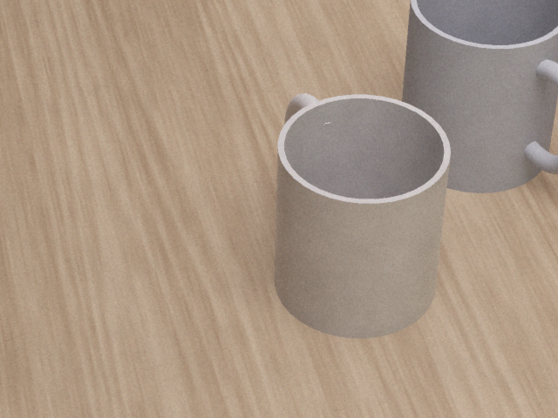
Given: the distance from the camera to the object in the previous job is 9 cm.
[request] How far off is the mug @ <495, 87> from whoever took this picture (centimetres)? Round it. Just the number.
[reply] 87
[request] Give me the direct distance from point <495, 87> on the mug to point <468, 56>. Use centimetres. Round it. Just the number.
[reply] 2
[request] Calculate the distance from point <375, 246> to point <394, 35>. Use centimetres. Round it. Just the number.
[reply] 26
